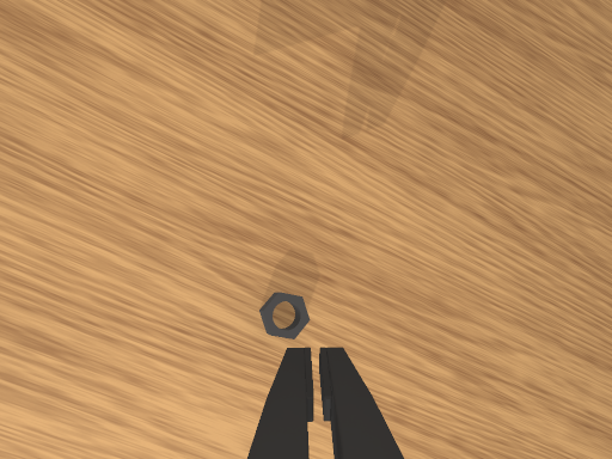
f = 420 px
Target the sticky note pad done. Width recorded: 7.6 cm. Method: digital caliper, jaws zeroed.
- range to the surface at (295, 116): 21.2 cm
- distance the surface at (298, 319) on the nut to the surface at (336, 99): 11.5 cm
